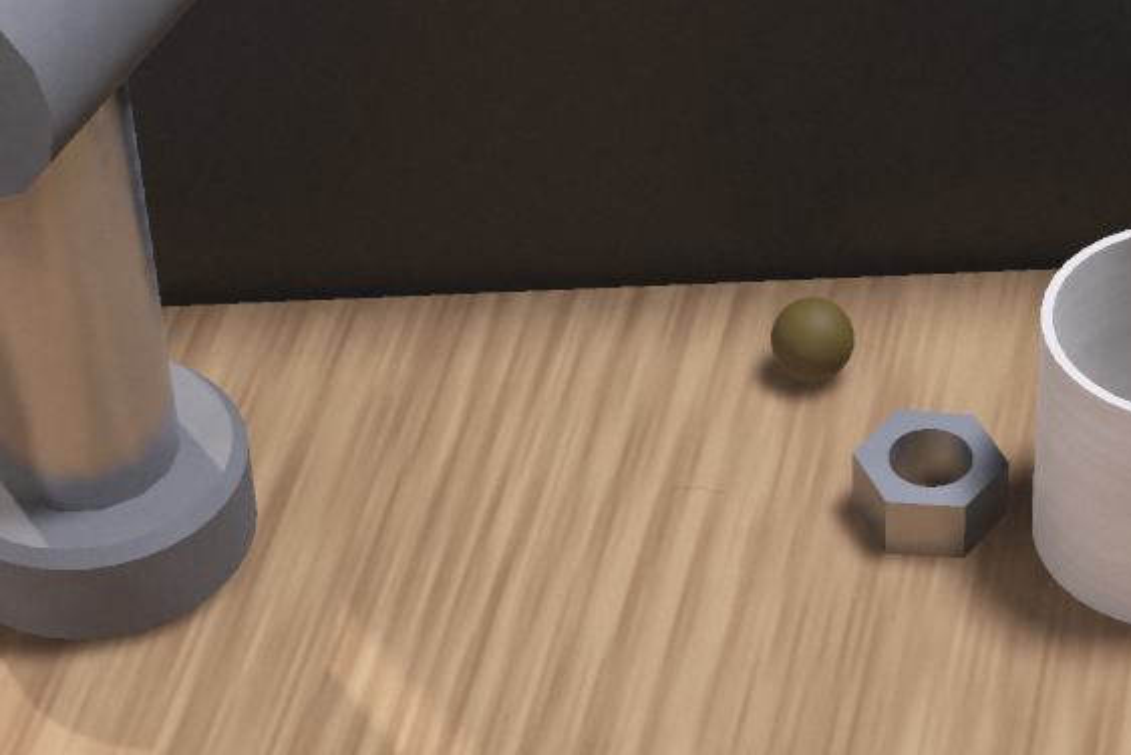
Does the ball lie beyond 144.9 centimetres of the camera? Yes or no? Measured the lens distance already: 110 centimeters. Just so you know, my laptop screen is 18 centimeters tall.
no

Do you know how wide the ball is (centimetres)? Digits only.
2.3

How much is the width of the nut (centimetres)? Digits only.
4.2

